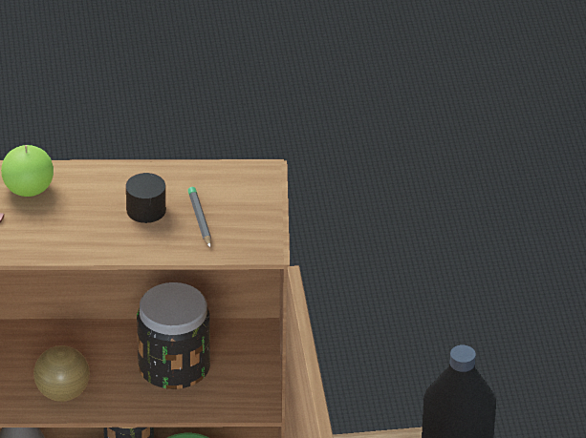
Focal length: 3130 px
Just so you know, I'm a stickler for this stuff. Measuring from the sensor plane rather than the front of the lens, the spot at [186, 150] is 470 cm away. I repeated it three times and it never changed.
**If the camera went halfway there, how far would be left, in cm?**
That would be 235 cm.

